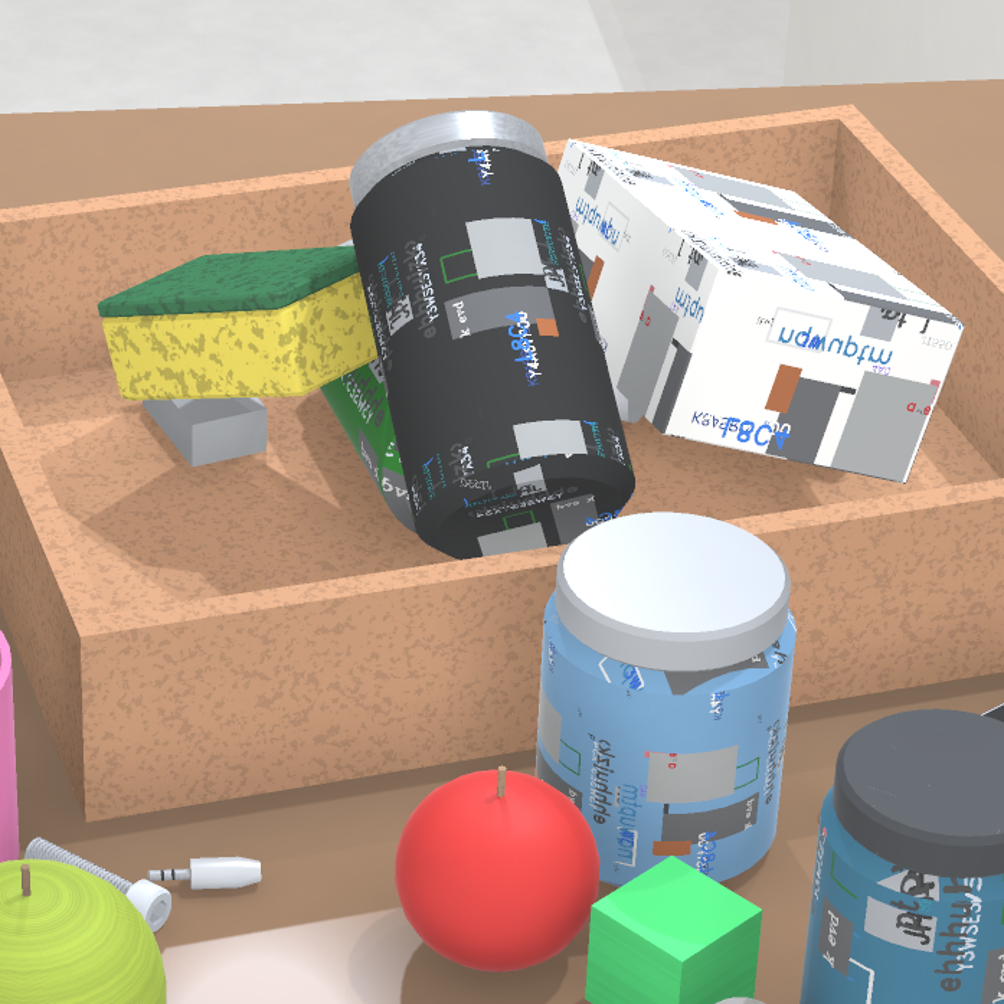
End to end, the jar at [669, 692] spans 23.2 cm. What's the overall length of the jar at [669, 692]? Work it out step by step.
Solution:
Physical span ≈ 23.2 cm (as stated)
Answer: 23.2 cm
